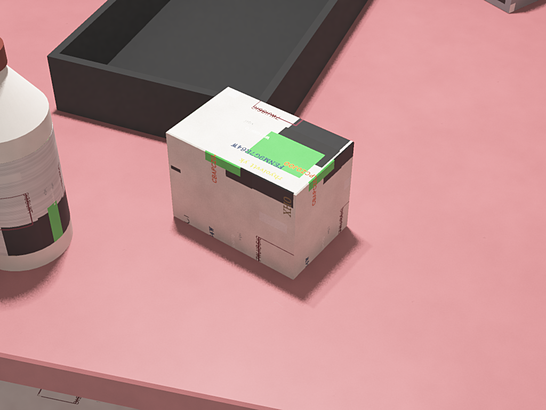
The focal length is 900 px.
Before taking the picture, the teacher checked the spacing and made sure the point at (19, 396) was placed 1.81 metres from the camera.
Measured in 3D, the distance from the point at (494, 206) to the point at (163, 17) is 0.448 metres.
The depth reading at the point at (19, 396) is 1.81 metres.
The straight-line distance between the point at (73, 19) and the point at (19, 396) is 1.028 metres.
